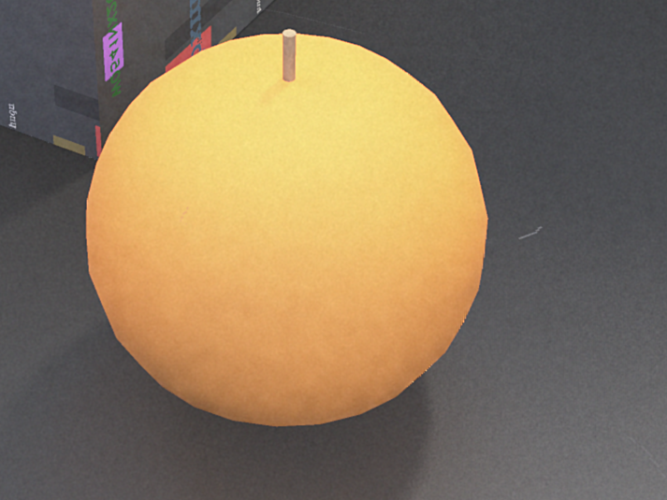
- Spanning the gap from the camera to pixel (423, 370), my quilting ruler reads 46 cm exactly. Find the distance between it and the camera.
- 46 cm
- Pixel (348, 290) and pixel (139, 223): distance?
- 5 cm
